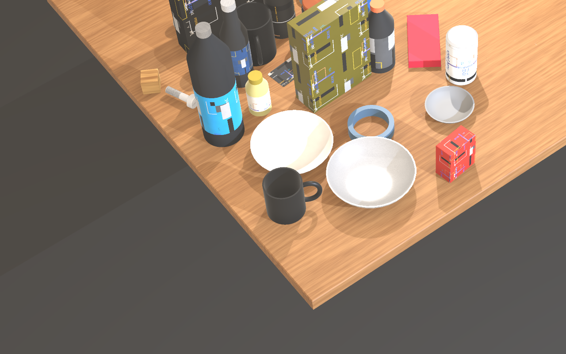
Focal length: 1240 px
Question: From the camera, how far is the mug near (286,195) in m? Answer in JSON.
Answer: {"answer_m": 2.5}

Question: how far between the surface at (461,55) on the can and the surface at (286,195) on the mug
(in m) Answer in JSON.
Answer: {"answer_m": 0.47}

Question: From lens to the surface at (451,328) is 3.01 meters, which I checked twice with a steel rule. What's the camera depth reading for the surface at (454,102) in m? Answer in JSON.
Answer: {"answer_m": 2.61}

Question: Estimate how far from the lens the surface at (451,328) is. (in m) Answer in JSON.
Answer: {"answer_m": 3.01}

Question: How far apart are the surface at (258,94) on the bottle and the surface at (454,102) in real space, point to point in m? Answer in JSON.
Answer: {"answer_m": 0.41}

